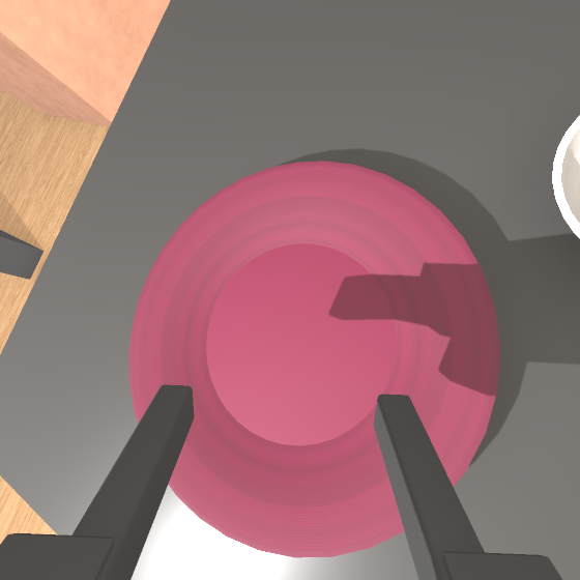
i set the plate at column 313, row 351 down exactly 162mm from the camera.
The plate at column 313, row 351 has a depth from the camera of 162mm.
